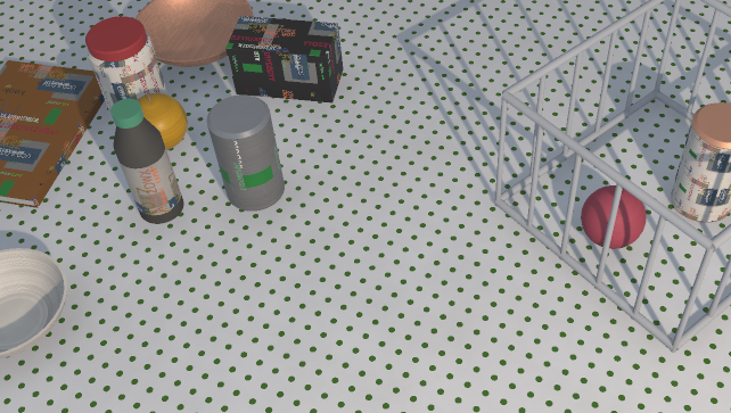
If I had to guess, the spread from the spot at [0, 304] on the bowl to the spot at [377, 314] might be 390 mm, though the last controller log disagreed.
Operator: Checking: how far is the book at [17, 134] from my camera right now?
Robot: roughly 1112 mm
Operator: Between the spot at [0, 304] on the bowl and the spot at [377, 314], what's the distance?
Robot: roughly 393 mm
